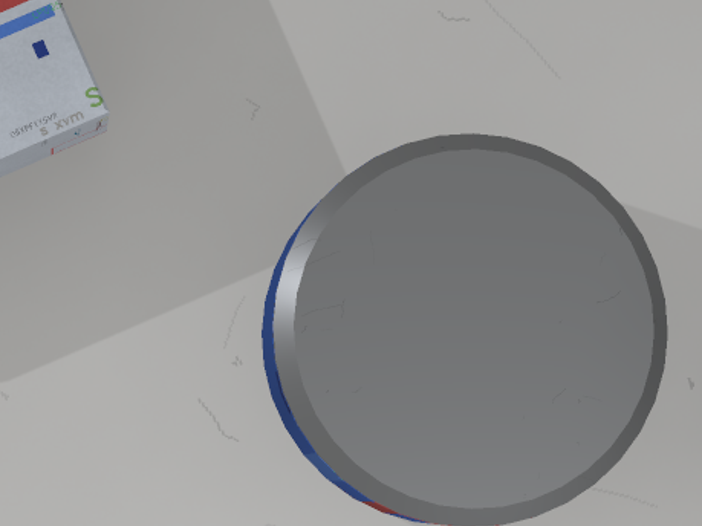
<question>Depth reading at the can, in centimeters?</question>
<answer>About 48.5 centimeters from the camera.</answer>
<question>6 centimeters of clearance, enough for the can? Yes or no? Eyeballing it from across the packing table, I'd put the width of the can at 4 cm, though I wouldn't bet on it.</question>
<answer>no</answer>
